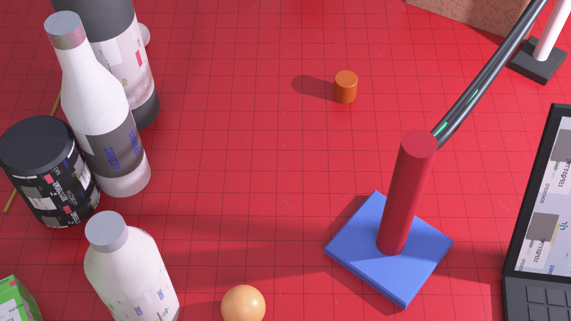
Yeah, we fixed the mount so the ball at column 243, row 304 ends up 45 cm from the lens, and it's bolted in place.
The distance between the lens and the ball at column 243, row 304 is 45 cm.
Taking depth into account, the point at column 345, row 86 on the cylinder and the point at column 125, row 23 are 21.6 cm apart.
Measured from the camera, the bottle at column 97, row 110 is 45.1 cm away.
